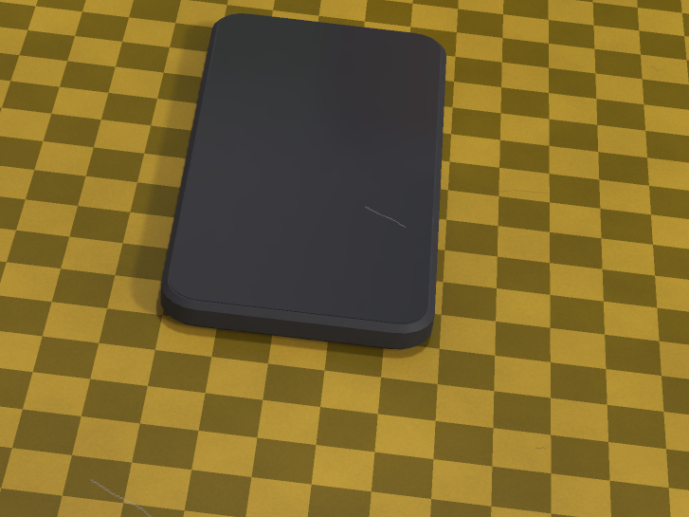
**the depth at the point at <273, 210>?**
65 centimetres

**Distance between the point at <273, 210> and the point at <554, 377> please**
9 centimetres

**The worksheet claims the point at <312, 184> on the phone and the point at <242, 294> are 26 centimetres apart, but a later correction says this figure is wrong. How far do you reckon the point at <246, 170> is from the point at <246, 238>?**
3 centimetres

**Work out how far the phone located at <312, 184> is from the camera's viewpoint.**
66 centimetres

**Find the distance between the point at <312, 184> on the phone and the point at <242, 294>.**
5 centimetres

